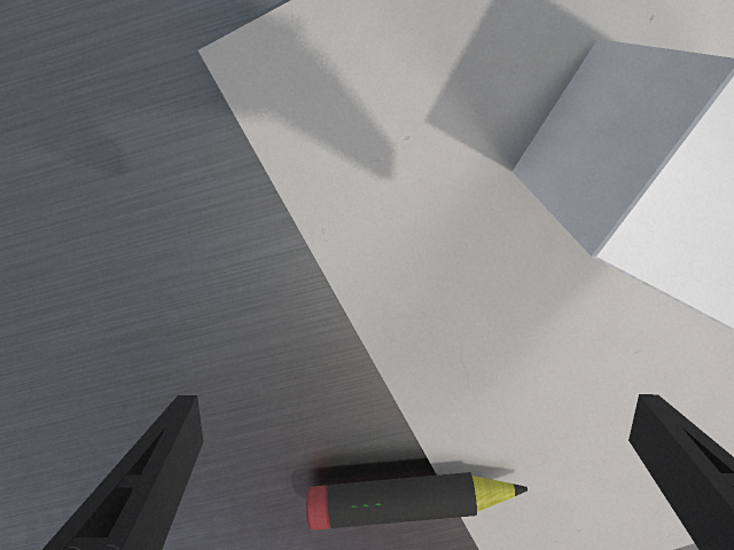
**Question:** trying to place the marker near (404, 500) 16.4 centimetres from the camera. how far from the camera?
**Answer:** 22.4 centimetres.

